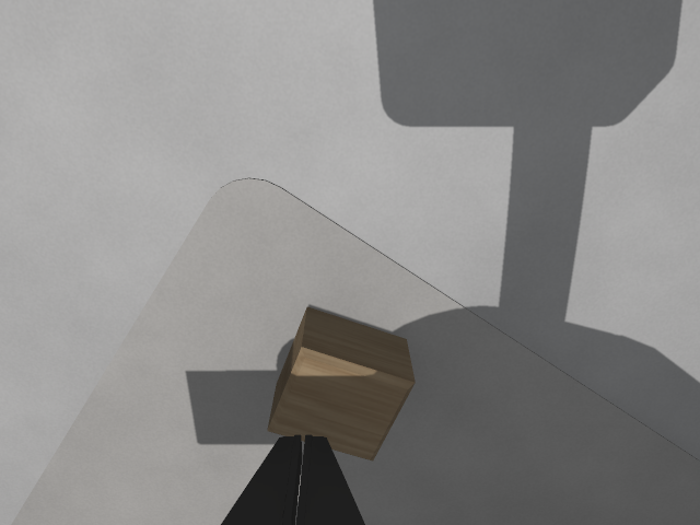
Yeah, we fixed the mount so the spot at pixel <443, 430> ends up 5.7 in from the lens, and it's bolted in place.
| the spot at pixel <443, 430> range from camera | 5.7 in |
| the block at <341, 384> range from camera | 4.4 in |
